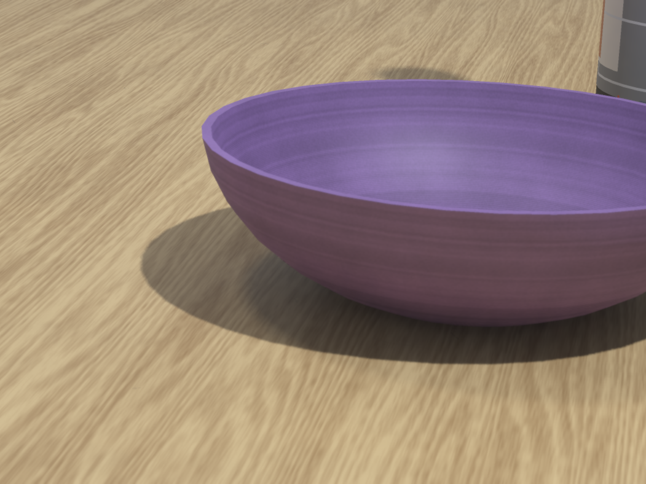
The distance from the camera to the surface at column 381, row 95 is 656 millimetres.
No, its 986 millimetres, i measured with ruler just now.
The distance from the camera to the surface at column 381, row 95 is 986 millimetres.
